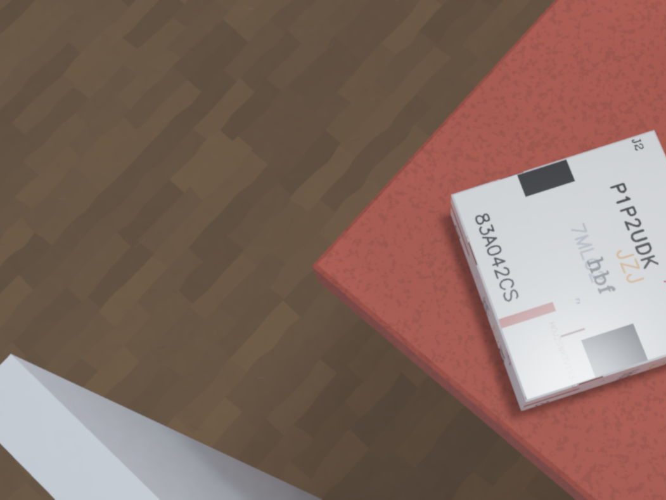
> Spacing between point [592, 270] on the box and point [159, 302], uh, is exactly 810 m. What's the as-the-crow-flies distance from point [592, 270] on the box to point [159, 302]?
Roughly 809 mm. The 810 m figure must have the wrong number or unit.
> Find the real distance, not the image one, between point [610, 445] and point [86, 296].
About 856 mm.
